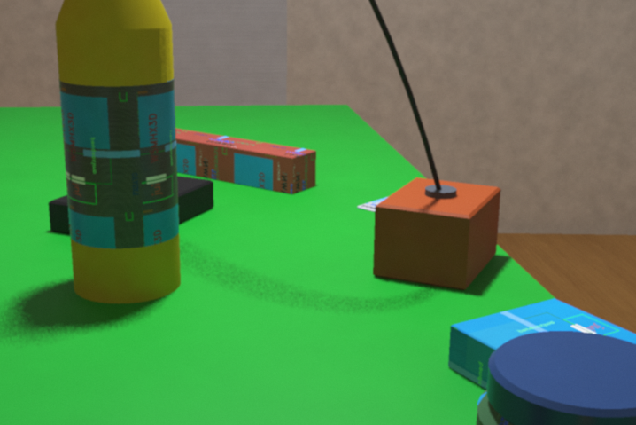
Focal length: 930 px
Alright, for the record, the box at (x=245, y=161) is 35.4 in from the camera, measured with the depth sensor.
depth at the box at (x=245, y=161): 35.4 in
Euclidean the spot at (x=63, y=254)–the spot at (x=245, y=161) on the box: 9.6 in
